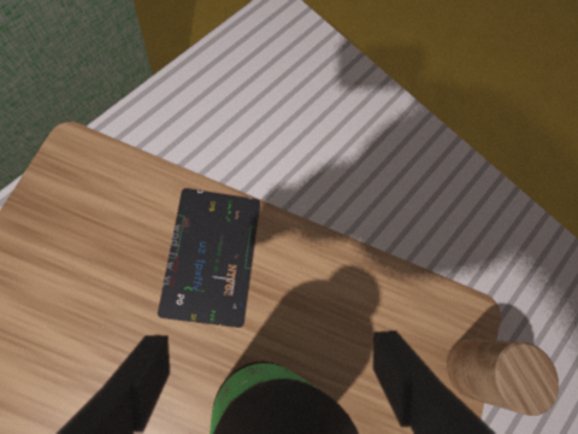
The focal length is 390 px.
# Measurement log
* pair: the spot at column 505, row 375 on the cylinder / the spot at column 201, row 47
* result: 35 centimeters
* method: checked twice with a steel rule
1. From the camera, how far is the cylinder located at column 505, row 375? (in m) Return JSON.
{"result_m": 0.255}
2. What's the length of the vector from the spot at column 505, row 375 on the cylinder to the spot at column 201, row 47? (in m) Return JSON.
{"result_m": 0.35}
